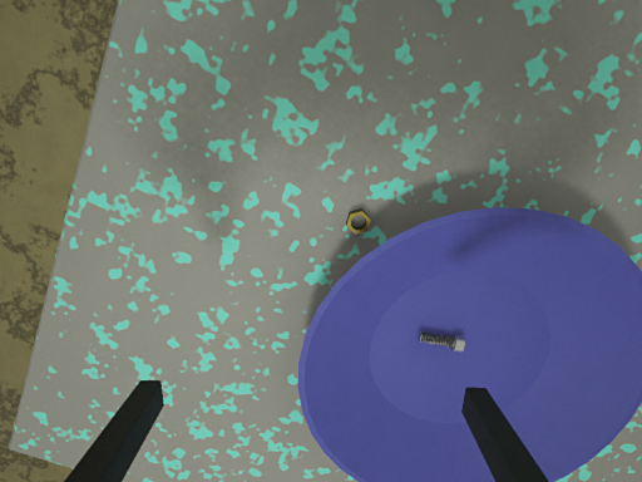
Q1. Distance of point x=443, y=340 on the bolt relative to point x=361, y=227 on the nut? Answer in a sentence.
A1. A string stretched from point x=361, y=227 on the nut to point x=443, y=340 on the bolt would measure 69 mm.

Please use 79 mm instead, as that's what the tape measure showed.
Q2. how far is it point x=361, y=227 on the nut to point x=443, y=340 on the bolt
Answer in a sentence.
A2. The direct distance between point x=361, y=227 on the nut and point x=443, y=340 on the bolt works out to 79 mm.

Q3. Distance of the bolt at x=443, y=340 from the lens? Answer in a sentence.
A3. The distance between the lens and the bolt at x=443, y=340 is 204 mm.

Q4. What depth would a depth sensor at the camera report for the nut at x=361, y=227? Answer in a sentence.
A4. The range from the camera to the nut at x=361, y=227 is 190 mm.

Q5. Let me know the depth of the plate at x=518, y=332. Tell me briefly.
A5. The depth of the plate at x=518, y=332 is 211 mm.

